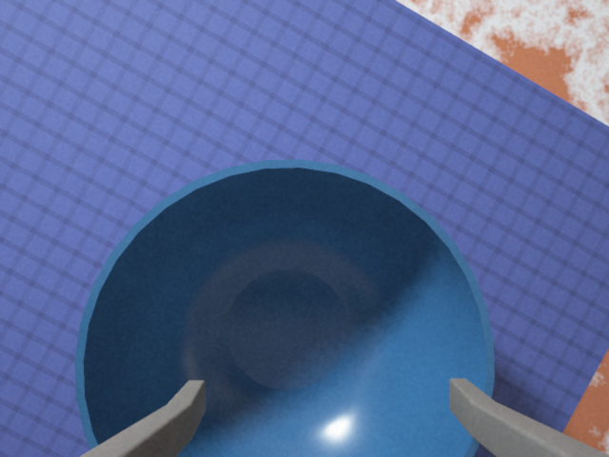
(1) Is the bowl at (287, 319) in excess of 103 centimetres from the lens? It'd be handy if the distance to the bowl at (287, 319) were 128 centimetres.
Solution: no
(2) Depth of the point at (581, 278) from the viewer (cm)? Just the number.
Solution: 23
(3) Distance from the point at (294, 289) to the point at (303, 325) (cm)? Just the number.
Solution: 2
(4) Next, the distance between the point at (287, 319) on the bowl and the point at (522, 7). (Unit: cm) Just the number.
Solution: 20
